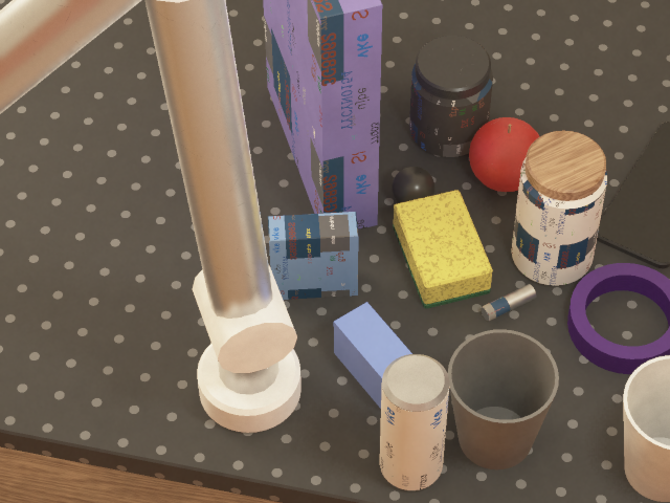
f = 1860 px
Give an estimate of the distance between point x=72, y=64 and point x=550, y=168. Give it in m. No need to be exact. 0.5 metres
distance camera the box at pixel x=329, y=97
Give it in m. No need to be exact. 1.6 metres
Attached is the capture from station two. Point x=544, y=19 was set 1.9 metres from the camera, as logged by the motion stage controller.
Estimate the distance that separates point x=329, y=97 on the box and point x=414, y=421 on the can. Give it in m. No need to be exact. 0.3 metres
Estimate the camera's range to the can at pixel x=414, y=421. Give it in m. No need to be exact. 1.5 metres
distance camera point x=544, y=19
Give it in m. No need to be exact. 1.9 metres
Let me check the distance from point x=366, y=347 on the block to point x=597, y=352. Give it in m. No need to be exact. 0.2 metres
